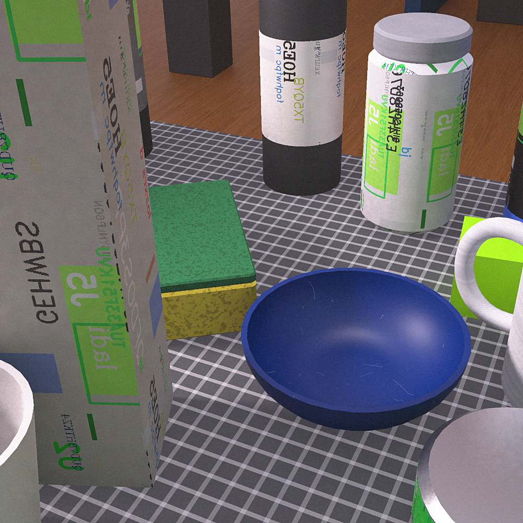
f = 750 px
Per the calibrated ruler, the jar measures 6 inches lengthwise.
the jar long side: 6 inches
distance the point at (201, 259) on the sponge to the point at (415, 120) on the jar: 7 inches
